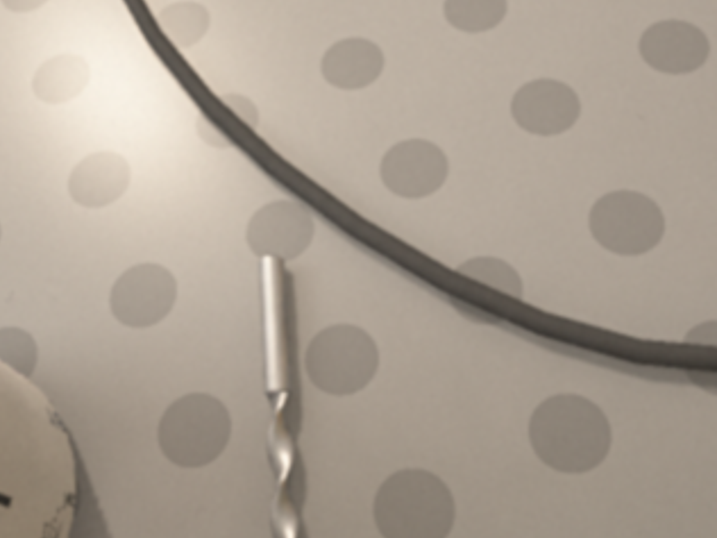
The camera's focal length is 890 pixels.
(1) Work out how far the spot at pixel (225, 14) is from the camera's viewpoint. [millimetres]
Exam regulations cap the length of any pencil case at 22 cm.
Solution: 257
